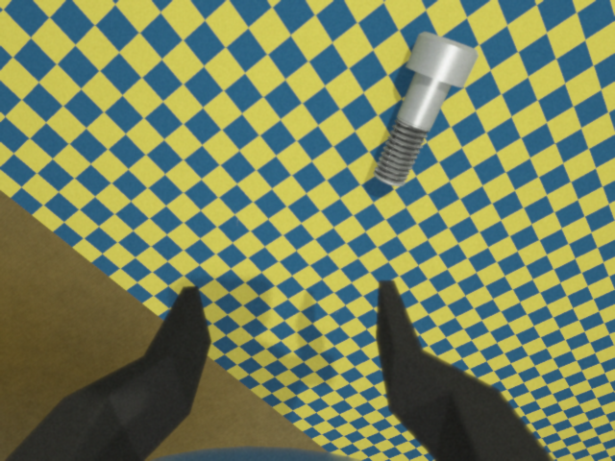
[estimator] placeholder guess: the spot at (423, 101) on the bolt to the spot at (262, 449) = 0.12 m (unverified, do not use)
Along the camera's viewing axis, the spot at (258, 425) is 1.45 m out.
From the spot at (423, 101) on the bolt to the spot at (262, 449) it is 0.145 m.
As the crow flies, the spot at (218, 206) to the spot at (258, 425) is 1.46 m.
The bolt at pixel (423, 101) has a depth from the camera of 0.157 m.
